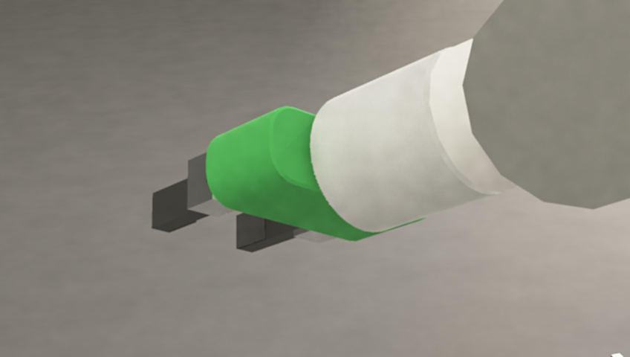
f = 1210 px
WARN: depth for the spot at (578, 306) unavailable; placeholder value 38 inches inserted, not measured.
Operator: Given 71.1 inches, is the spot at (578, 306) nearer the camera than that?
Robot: yes
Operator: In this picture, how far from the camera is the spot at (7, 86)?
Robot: about 81.5 inches
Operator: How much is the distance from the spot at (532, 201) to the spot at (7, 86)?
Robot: about 40.4 inches
